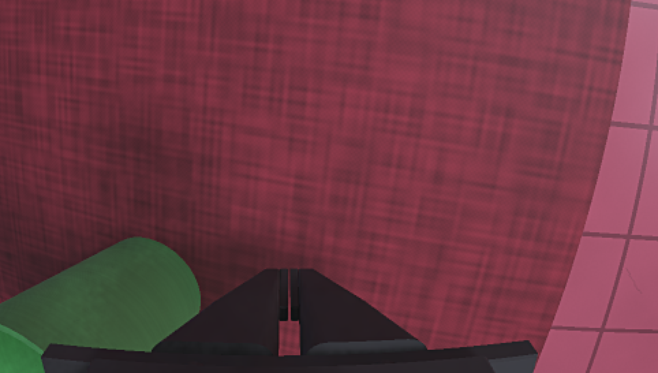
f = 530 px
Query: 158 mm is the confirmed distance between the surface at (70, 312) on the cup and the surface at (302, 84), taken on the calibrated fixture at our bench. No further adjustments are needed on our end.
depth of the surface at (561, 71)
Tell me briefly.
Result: The camera is 235 mm from the surface at (561, 71).
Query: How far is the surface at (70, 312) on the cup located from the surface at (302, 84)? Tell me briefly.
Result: It comes to 158 mm.
